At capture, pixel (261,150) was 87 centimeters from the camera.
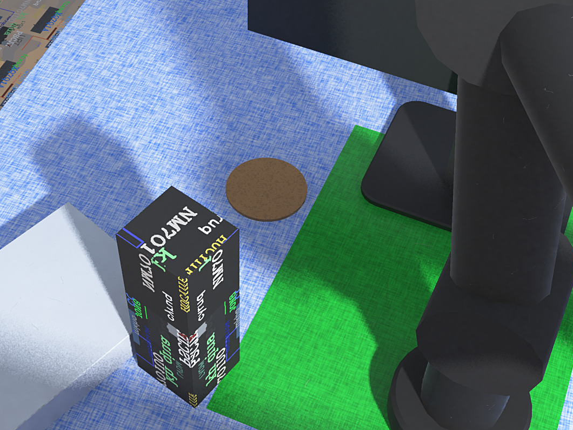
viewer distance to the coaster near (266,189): 83.6 centimeters
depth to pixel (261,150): 87 centimeters
